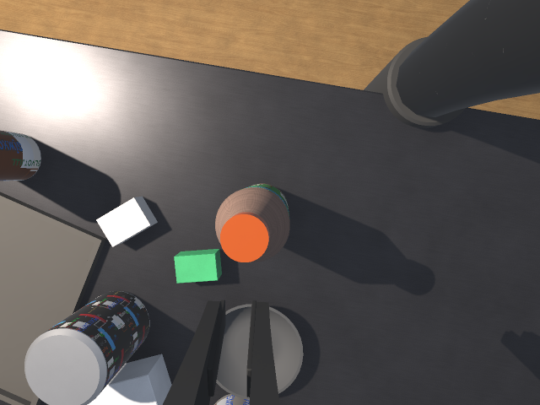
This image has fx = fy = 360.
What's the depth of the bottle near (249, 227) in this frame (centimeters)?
22.2cm.
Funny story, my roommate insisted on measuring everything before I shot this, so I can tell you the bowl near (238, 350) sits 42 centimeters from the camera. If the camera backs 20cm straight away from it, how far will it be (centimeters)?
62cm.
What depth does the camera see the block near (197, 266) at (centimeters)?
39.1cm.
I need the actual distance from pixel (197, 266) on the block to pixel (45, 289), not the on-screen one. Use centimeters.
19.2cm.
